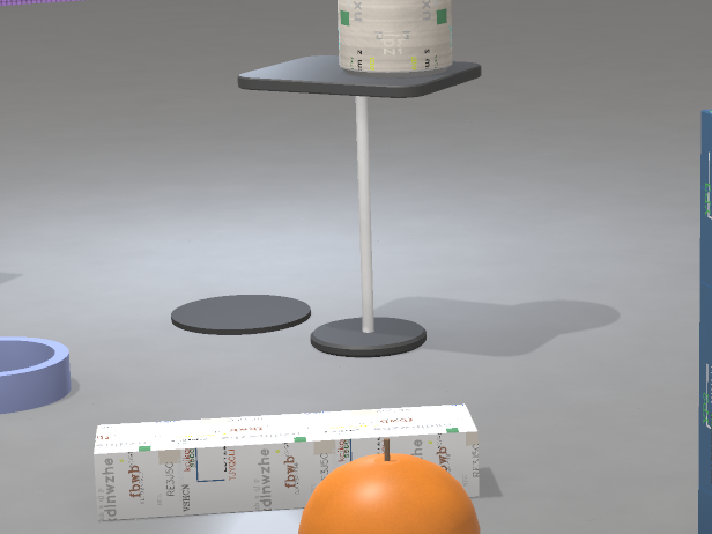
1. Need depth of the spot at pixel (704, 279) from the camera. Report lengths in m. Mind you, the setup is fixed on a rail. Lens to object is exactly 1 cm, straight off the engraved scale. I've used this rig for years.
About 1.01 m, going by the photo. Is 1 cm a typo?
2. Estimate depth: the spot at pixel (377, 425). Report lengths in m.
1.131 m
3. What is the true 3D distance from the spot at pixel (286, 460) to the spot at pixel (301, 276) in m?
0.524 m
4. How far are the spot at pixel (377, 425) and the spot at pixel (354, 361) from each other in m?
0.264 m
